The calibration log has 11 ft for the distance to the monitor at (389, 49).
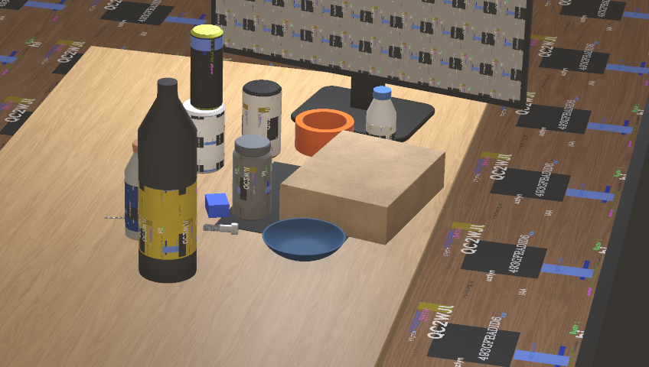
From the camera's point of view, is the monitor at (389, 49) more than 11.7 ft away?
nope
